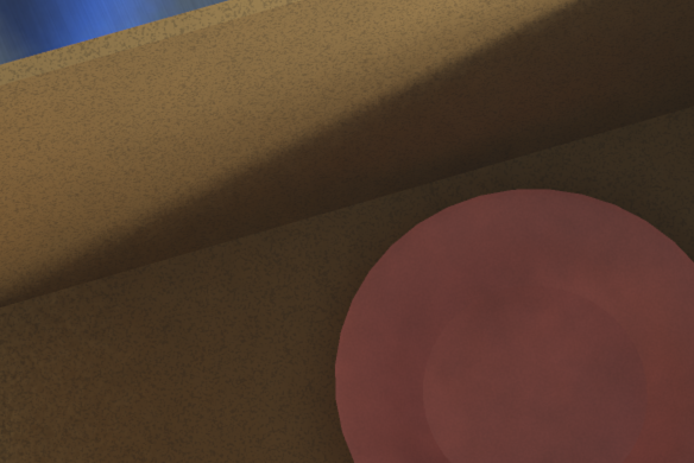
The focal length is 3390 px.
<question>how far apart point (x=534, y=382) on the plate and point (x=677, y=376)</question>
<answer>0.06 metres</answer>
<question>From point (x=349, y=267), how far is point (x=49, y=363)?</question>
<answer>0.12 metres</answer>
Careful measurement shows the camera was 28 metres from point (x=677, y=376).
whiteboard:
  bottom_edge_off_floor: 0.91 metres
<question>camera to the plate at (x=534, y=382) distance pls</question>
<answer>1.32 metres</answer>
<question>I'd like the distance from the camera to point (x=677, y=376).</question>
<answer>28 metres can't be right. It looks like about 1.32 metres.</answer>
